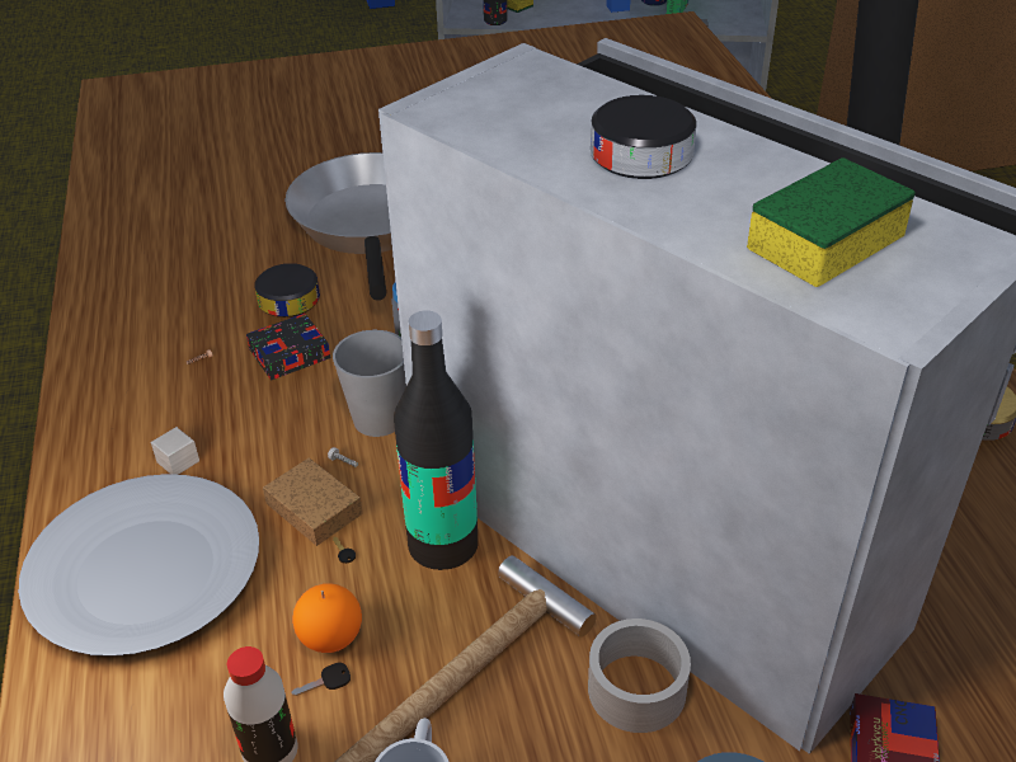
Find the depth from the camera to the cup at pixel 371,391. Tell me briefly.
Maybe 127.7 centimeters.
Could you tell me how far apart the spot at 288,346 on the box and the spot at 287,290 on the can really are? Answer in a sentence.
They're about 11.2 centimeters apart.
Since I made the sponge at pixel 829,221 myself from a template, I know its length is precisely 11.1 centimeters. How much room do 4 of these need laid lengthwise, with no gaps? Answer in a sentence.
Going by the figure you gave, it's 44.4 centimeters.
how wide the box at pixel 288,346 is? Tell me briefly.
8.6 centimeters wide.
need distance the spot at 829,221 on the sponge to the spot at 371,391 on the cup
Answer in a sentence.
It comes to 63.5 centimeters.
